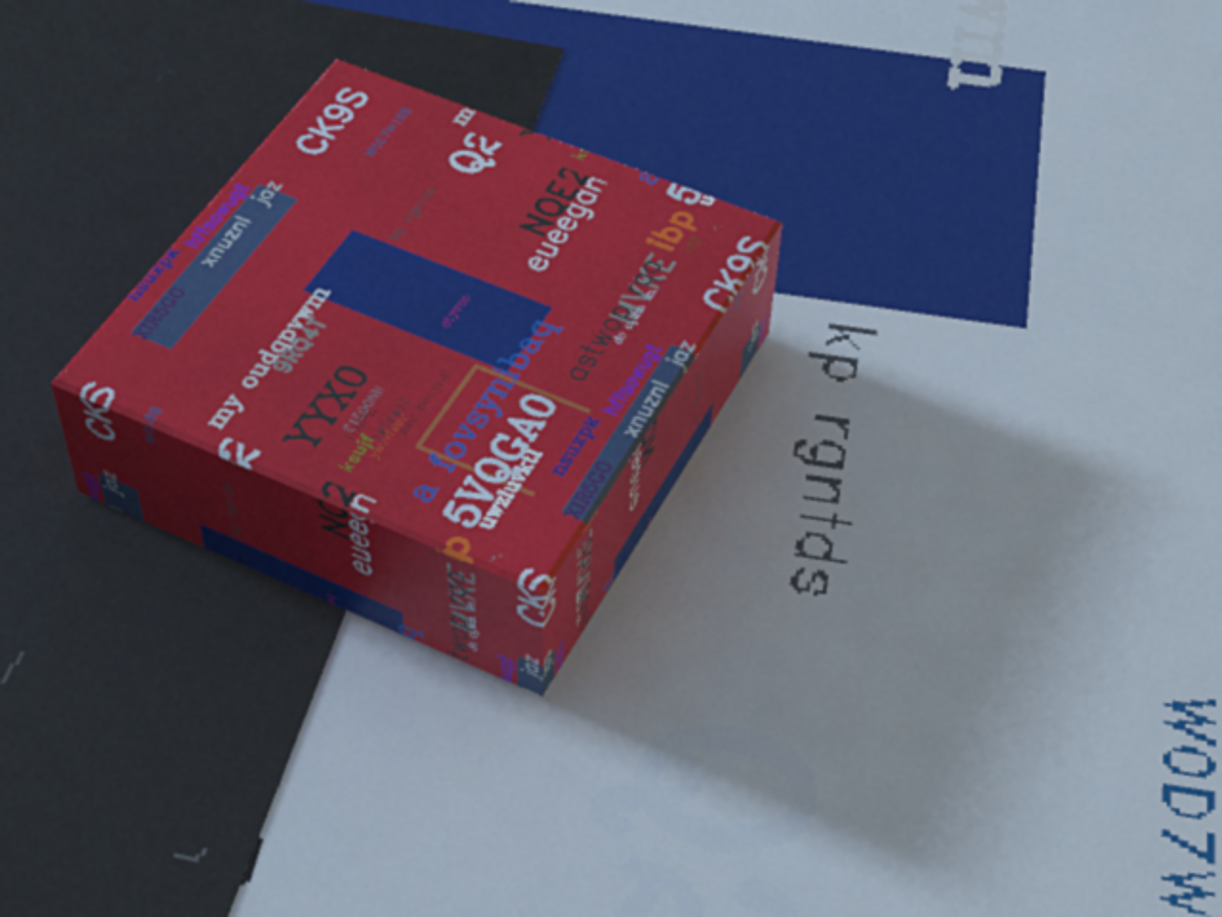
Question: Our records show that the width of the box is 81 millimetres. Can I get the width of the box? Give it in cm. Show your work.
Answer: Actual size: about 8.1 cm (from the question)
So the width is 8.1 cm.
